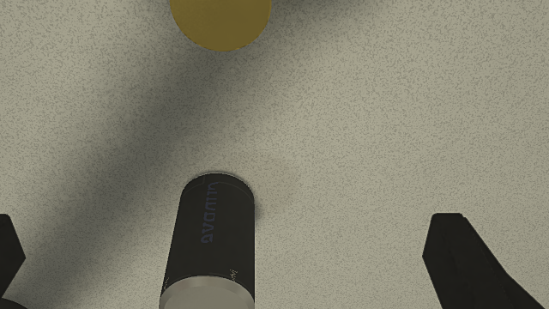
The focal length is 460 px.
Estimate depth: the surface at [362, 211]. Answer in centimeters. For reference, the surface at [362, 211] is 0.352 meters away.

It's 35.2 centimetres away.

